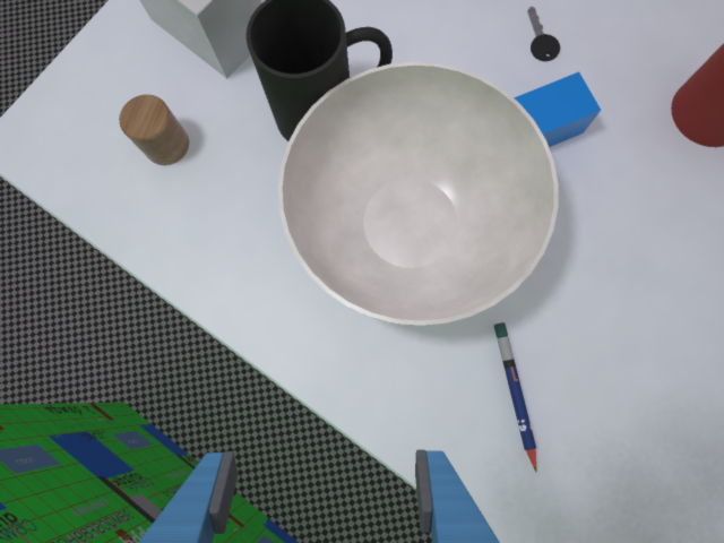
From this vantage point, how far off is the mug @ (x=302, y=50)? 459mm
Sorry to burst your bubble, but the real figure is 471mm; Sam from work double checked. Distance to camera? 471mm
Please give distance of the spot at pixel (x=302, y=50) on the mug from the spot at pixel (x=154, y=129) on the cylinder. 141mm
